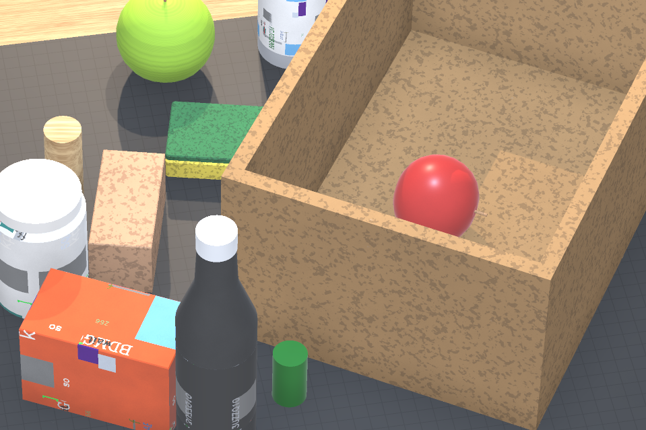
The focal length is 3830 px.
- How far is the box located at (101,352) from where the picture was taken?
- 2.84 metres.
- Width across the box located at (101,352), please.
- 0.12 metres.
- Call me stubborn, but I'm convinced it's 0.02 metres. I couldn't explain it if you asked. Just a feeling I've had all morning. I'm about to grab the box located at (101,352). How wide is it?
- 0.12 metres.
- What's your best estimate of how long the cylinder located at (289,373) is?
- 0.05 metres.
